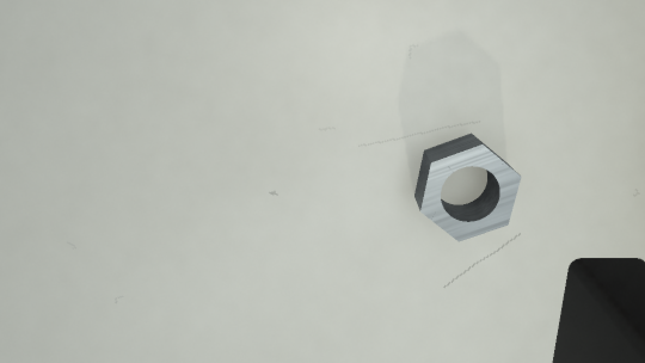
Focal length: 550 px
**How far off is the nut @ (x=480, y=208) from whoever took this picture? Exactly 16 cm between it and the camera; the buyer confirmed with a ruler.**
16 cm.

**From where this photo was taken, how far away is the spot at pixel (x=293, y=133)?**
16.2 cm.

